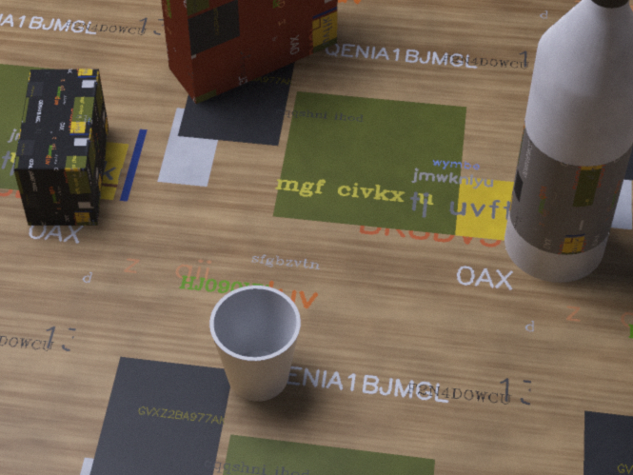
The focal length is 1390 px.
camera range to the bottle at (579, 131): 107.4 cm
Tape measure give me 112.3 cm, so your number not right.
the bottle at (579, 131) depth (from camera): 112.3 cm
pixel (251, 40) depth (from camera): 139.6 cm
